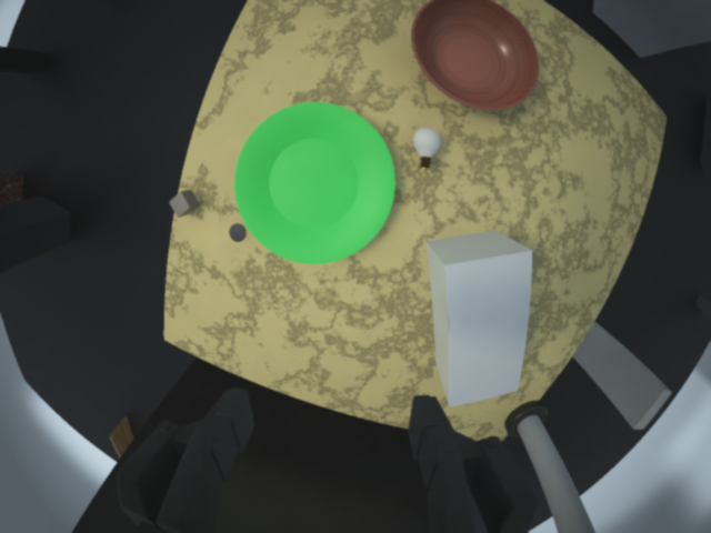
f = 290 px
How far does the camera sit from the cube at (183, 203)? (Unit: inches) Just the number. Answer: 12.3
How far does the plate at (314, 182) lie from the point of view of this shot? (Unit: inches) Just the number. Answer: 12.6
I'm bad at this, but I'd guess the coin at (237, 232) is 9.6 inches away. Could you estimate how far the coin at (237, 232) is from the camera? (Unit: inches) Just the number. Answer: 13.6
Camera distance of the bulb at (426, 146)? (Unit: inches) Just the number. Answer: 11
